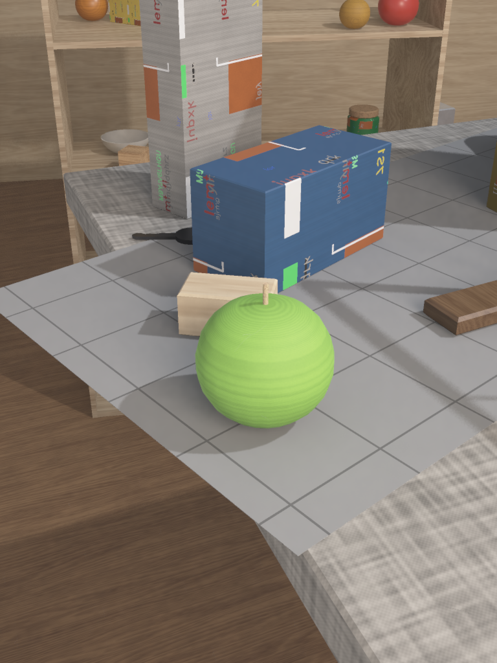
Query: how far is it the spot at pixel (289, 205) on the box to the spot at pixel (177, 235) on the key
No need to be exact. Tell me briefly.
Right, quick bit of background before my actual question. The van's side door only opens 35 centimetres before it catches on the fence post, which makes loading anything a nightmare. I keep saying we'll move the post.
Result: roughly 12 centimetres
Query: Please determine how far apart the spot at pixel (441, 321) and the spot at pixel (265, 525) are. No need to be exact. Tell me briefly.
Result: Approximately 19 centimetres.
